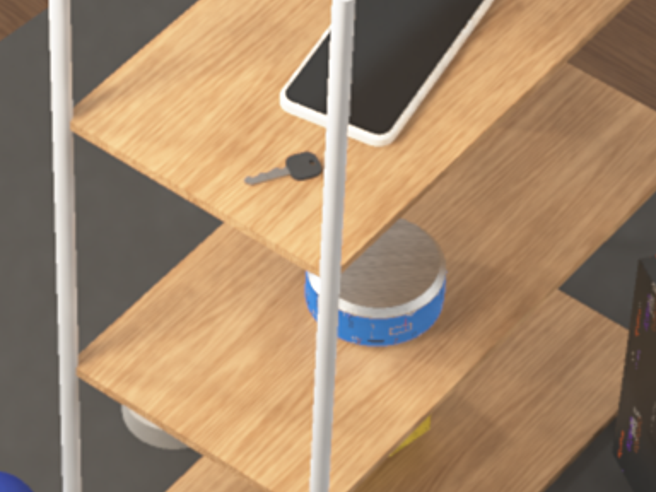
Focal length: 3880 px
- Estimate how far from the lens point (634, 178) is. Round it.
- 2.5 metres
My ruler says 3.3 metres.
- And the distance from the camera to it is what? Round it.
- 3.3 metres
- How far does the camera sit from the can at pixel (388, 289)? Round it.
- 3.1 metres
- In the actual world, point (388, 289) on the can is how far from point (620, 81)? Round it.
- 2.5 metres
